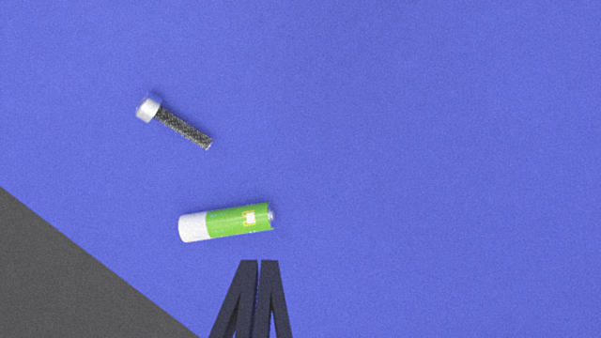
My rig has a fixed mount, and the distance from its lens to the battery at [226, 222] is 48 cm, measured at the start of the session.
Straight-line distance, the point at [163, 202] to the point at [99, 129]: 9 cm.
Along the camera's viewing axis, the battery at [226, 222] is 48 cm out.
